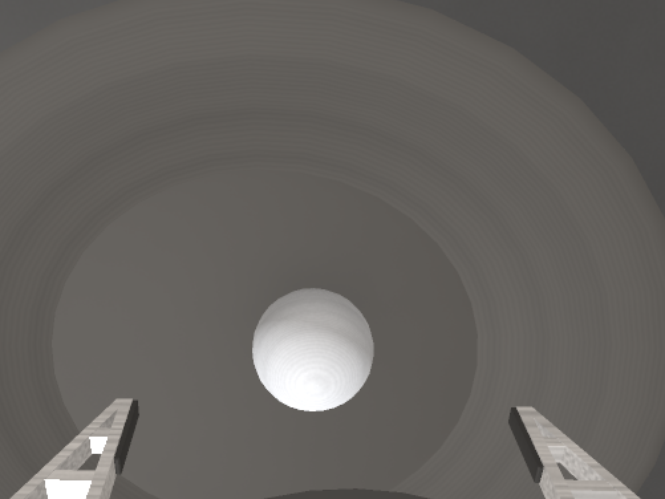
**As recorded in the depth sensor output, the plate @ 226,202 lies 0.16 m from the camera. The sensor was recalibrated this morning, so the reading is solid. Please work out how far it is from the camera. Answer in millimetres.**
160 mm

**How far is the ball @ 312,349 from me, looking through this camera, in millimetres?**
148 mm

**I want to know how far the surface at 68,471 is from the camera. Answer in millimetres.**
125 mm

